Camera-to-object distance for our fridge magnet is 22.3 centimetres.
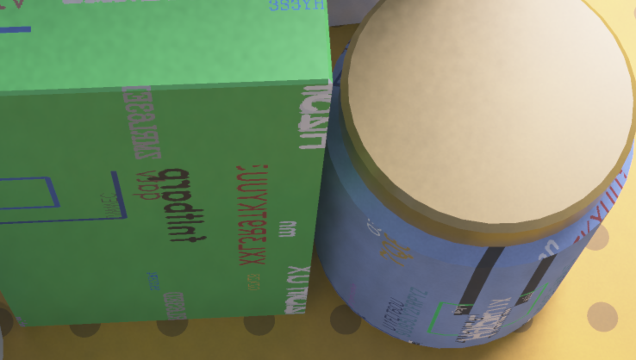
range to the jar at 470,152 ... 36.9 centimetres
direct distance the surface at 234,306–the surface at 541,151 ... 12.8 centimetres
